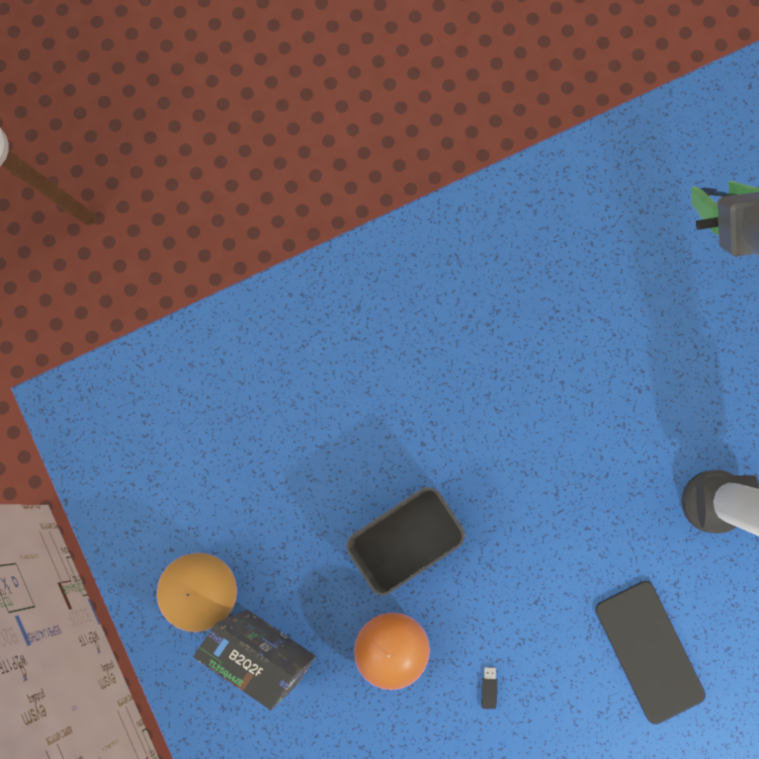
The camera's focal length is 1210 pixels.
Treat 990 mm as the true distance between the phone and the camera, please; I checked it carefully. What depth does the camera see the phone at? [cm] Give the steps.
Depth = 99.0 cm (given)
So the depth is 99.0 cm.
